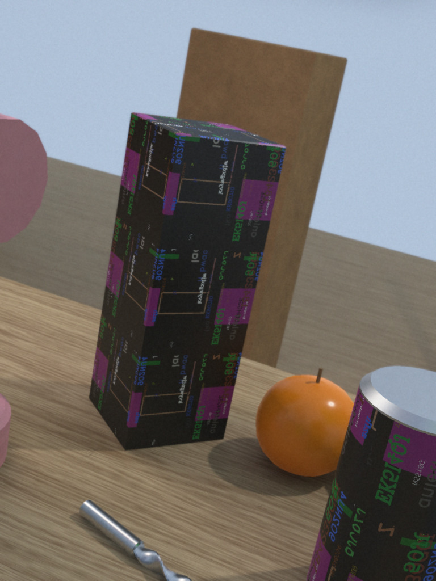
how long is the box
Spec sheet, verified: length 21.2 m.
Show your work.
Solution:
21.2 m can't be right, so I'll go by the picture.
Depth ≈ 49.0 cm
Edge pixels: (161, 445), (209, 122)
Apparent span = √((209 - 161)² + (445 - 122)²) = 327 px
Focal length ≈ 760 px
True span = depth × apparent span / focal length = 49.0 × 327 / 760 = 21.1 cm
